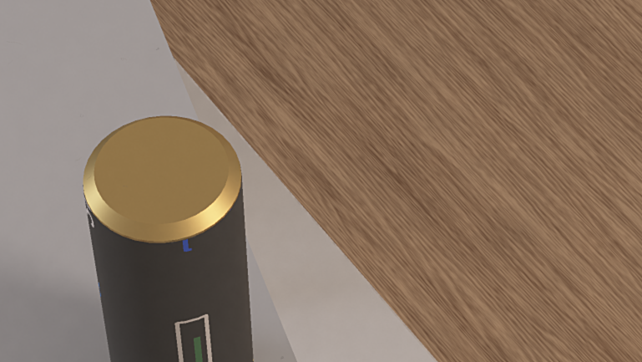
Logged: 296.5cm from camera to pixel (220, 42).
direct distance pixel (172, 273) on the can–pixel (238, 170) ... 5.5cm
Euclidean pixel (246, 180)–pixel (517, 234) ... 104.7cm
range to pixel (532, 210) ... 278.6cm
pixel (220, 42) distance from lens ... 296.5cm
